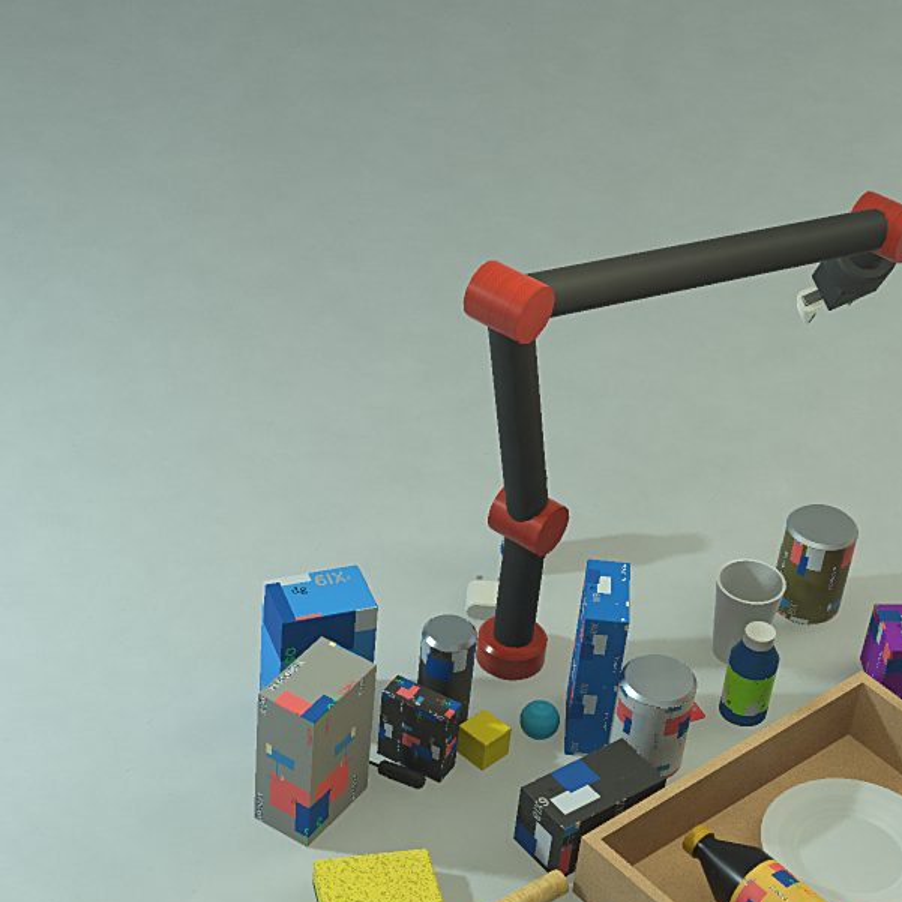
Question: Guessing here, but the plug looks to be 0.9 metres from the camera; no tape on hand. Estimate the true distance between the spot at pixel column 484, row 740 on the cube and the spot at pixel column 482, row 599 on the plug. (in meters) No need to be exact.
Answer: 0.2

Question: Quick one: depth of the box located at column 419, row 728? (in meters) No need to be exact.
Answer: 2.3

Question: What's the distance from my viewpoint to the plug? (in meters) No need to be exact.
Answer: 2.5

